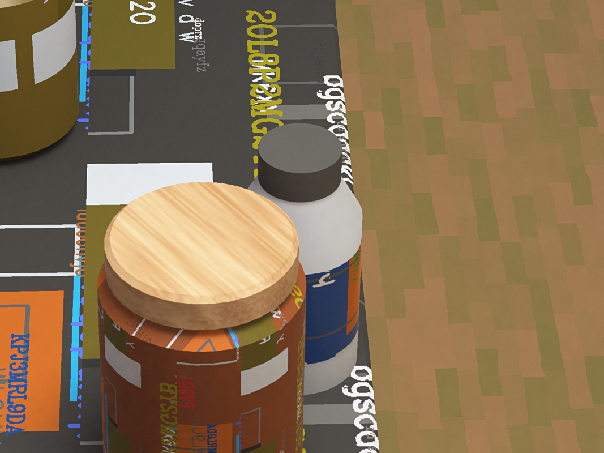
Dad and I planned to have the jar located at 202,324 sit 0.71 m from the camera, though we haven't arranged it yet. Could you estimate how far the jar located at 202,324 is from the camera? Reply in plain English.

The jar located at 202,324 has a depth from the camera of 0.896 m.

